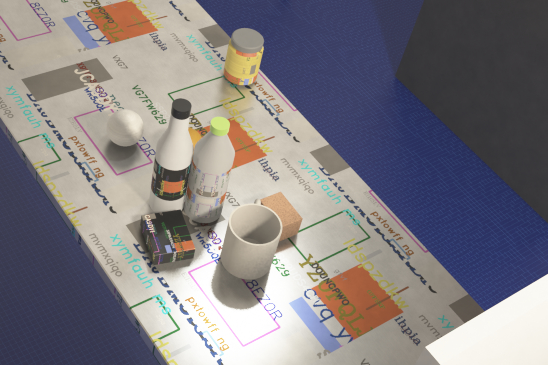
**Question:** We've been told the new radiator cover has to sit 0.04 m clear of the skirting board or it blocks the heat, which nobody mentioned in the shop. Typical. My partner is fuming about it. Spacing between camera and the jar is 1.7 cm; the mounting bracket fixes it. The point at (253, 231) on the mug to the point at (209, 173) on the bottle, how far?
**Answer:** 0.13 m

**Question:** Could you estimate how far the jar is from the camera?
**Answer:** It looks closer to 1.7 m, so I'd double-check that 1.7 cm.

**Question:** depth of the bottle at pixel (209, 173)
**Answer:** 1.41 m

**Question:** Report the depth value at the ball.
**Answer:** 1.54 m

